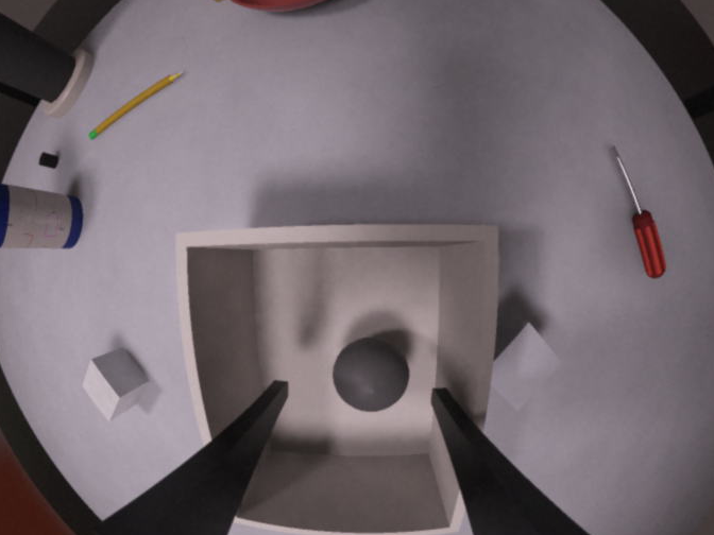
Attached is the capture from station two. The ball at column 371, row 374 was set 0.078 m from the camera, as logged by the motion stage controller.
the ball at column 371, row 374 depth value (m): 0.078
